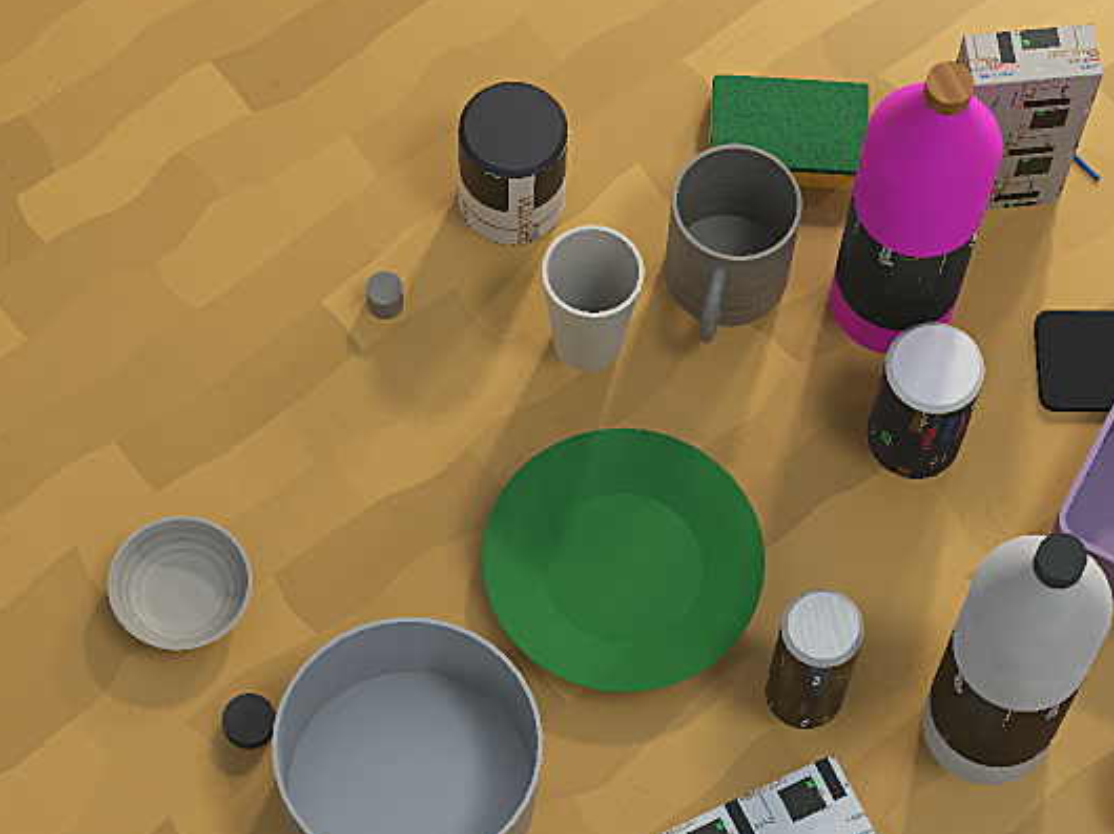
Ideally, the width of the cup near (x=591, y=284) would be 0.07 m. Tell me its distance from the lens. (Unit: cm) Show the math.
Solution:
True size ≈ 6.1 cm
Edges: (547, 298), (635, 298)
Size in pixels = 635 - 547 = 88 px
Focal length ≈ 3360 px
Distance from the camera = focal length · true size / size in pixels = 3360 · 6.1 / 88 = 232.9 cm
